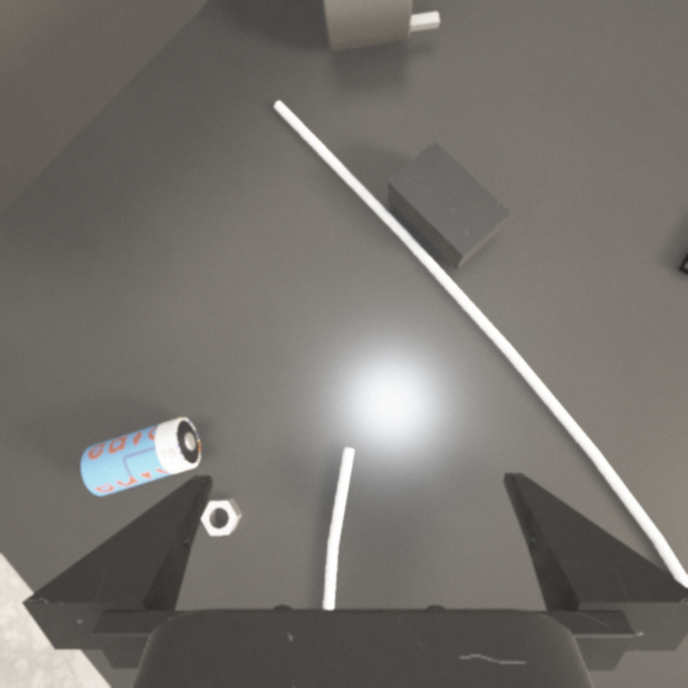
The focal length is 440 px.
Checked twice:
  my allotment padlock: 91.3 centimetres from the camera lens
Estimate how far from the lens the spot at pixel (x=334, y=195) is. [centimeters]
25.3 centimetres
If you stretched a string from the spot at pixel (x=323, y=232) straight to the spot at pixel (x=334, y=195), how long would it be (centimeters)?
2.3 centimetres
